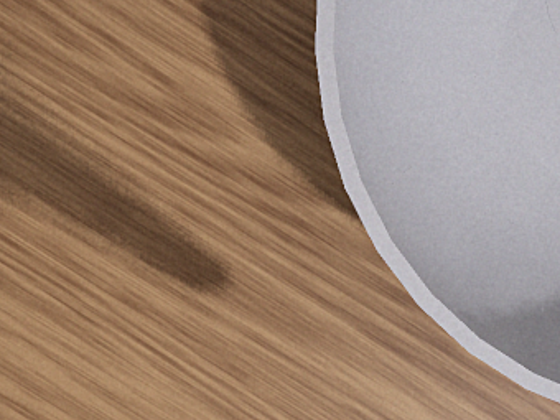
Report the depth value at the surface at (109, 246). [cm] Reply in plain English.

The depth is 22.6 cm.

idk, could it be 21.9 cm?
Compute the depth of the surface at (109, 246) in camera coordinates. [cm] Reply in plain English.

Around 22.6 cm.

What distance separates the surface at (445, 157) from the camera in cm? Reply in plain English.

It's about 21.5 cm away.

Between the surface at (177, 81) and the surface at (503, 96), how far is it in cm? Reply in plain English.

It comes to 7.1 cm.

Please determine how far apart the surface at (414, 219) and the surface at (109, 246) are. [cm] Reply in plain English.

It comes to 7 cm.

